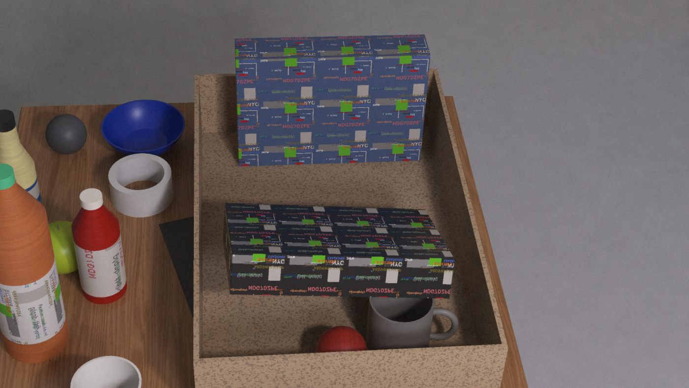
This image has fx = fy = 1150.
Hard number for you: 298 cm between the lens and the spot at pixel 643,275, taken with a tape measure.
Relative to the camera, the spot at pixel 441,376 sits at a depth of 164 cm.
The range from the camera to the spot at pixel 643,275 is 298 cm.
